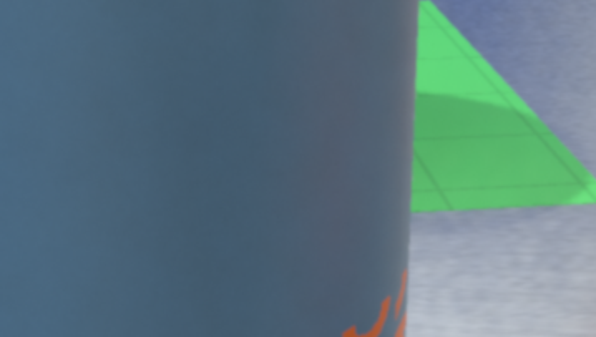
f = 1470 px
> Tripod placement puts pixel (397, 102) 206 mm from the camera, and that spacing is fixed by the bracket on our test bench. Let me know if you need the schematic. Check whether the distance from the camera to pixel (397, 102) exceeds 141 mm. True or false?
true
